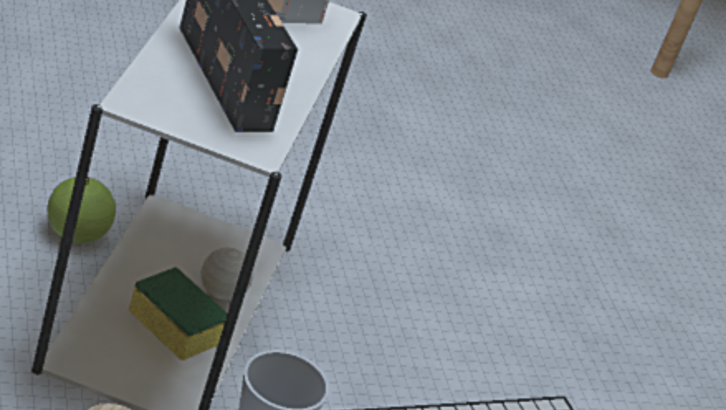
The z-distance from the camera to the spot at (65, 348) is 5 ft.
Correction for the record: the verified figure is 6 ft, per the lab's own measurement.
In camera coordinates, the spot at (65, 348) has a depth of 6 ft.
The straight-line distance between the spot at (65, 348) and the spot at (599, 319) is 2 ft.
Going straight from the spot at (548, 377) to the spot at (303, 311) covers 1 ft.
